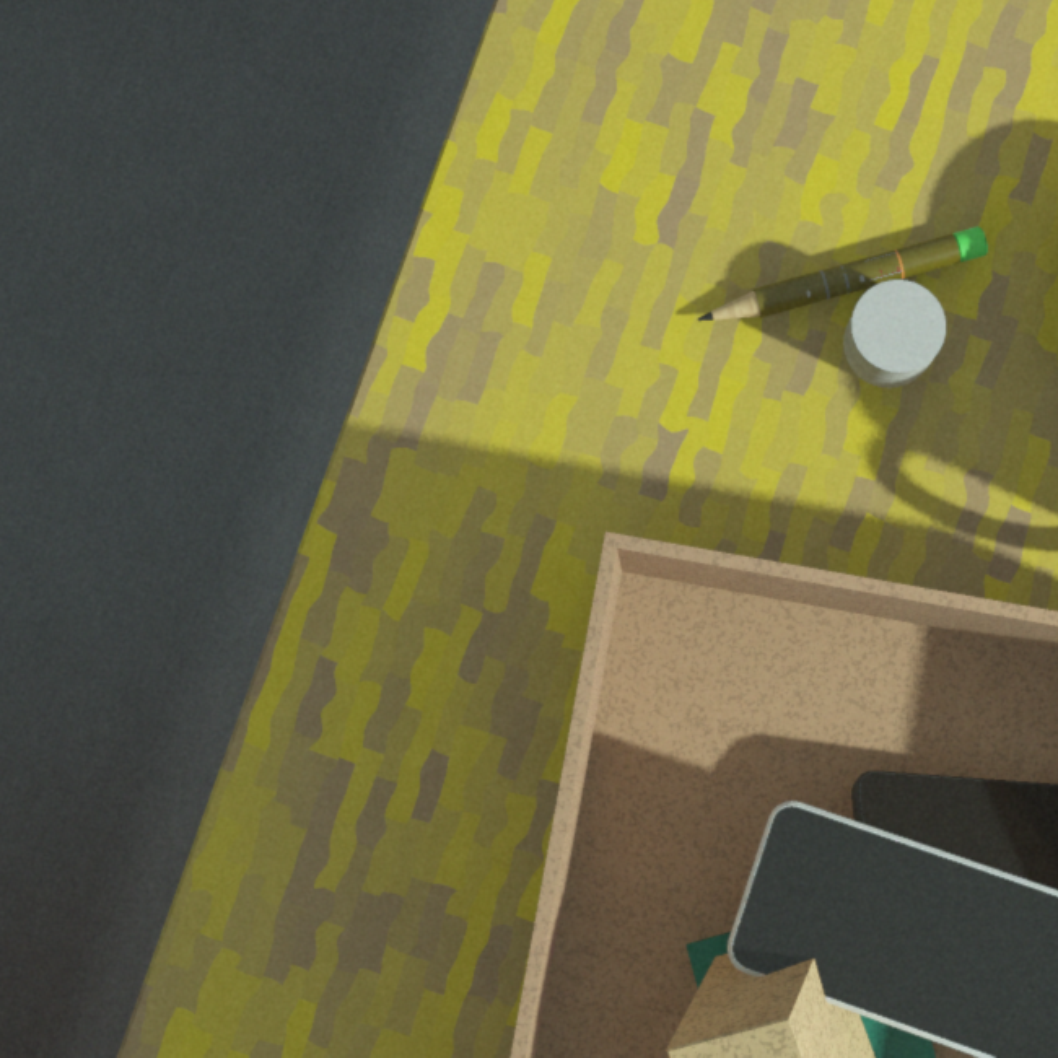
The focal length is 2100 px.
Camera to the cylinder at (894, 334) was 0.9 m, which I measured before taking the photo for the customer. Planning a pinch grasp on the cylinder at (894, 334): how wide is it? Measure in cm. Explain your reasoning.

Distance ≈ 90.0 cm (from the question)
Endpoints: (856, 307), (932, 361)
Size in pixels = √((932 − 856)² + (361 − 307)²) = 93 px
Actual size = distance × size in pixels / focal length = 90.0 × 93 / 2100 = 4.0 cm
